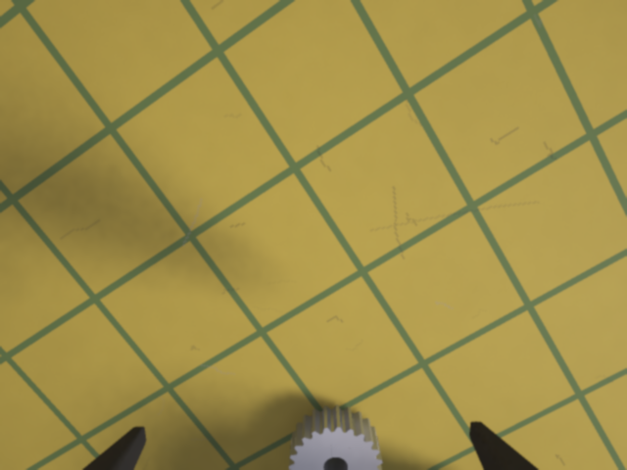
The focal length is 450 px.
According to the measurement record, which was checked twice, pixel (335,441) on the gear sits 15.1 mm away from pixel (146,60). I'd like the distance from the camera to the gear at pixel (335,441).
17 cm
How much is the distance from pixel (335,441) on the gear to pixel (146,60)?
It looks closer to 15.1 cm, so I'd double-check that 15.1 mm.
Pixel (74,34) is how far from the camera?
14.7 cm
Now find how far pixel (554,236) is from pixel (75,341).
18.4 cm
